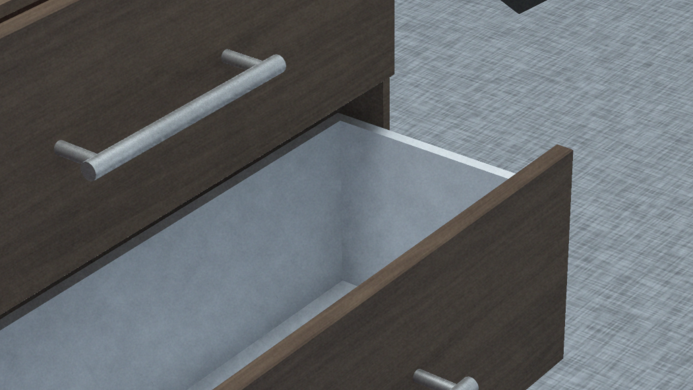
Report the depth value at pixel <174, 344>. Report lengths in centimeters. 130.3
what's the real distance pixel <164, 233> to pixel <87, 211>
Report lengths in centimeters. 12.7
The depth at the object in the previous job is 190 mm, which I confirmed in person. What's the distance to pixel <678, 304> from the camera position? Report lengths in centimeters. 329.2
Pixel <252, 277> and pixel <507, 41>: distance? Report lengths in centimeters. 281.1
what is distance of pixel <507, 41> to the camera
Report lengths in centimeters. 411.4
